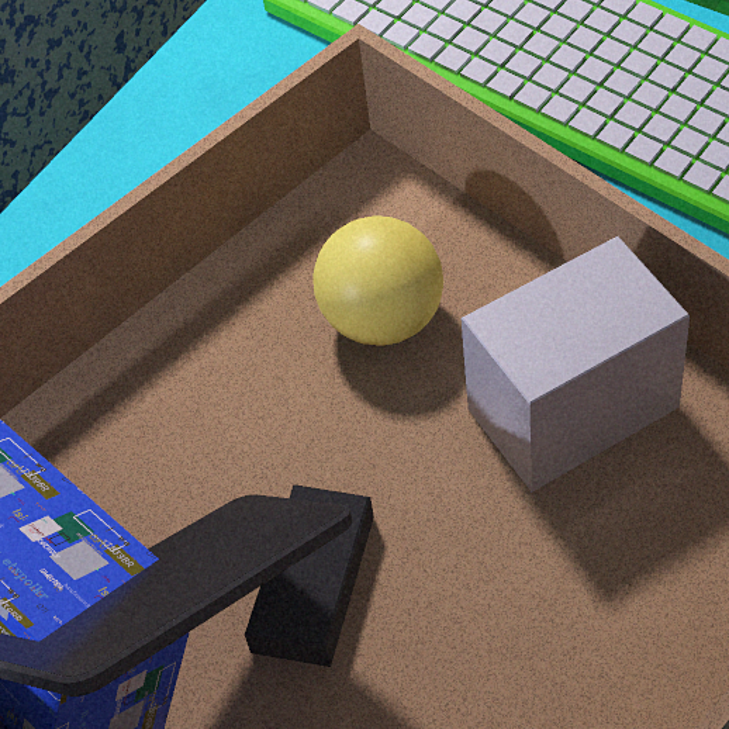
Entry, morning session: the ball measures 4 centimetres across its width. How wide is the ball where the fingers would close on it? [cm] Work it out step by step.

Physical span ≈ 4.0 cm, as given
No estimate is needed, so the answer is 4.0 cm.
